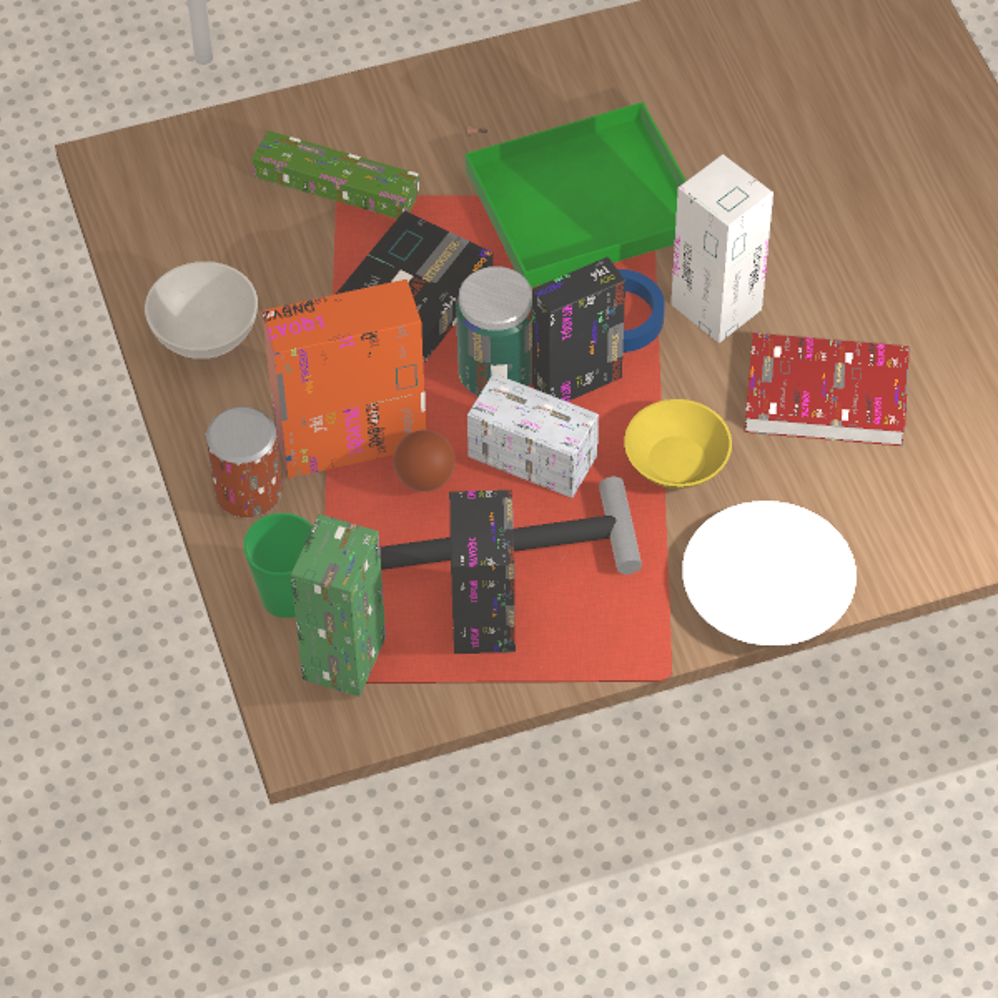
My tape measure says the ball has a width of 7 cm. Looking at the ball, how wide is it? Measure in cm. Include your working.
True size ≈ 7.0 cm (as stated)
There's nothing to calculate: the width is 7.0 cm.
